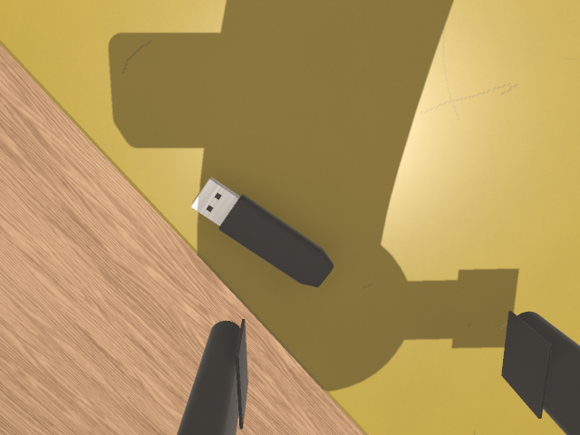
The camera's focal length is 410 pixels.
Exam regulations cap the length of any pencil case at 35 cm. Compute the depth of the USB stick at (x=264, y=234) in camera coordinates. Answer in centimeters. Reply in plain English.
In camera coordinates, the USB stick at (x=264, y=234) has a depth of 14 centimeters.
